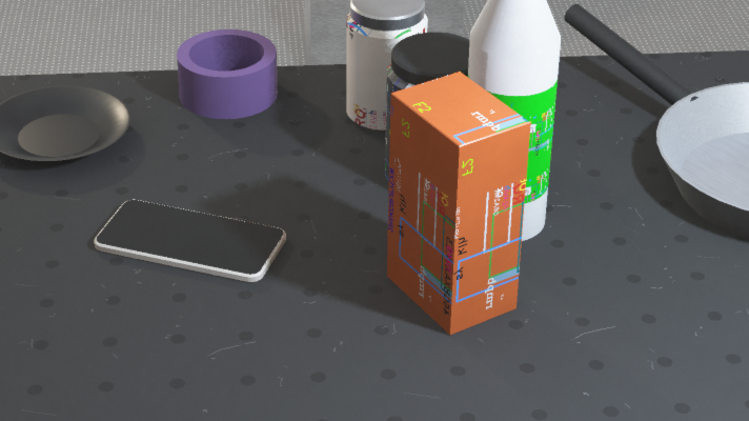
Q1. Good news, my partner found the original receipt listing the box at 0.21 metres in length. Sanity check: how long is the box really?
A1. 0.21 metres.

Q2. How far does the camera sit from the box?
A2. It's 1.22 metres away.

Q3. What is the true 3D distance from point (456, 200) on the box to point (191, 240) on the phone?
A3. It comes to 0.28 metres.

